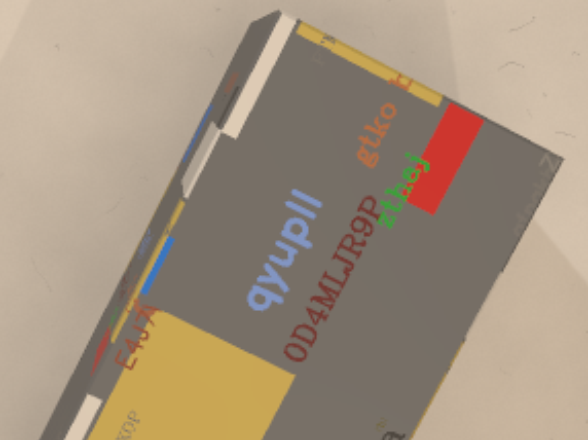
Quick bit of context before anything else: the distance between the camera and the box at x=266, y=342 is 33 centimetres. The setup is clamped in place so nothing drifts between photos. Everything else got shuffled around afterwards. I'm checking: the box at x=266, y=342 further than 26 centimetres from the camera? Yep.
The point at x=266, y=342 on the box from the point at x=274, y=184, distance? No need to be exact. 5 centimetres.
